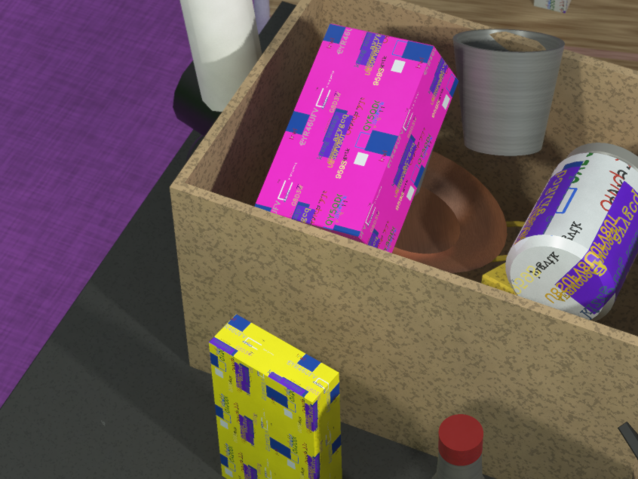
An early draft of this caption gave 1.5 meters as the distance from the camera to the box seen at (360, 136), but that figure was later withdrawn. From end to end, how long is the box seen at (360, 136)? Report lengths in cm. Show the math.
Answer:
Depth ~ 155.6 cm
Endpoints: (323, 229), (397, 37)
Span in the image = sqrt((397 - 323)**2 + (229 - 37)**2) = 206 px
Focal length ~ 2070 px
Actual span = depth * span in the image / focal length = 155.6 * 206 / 2070 = 15.5 cm
